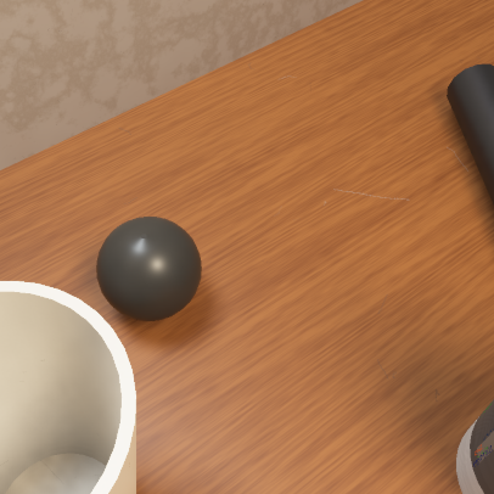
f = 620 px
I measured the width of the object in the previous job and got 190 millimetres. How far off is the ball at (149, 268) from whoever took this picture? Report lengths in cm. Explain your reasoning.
Actual size: about 3.8 cm
Edges: (96, 268), (201, 268)
Size in the image = 201 - 96 = 105 px
Depth = focal length * actual size / size in the image = 620 * 3.8 / 105 = 22.4 cm
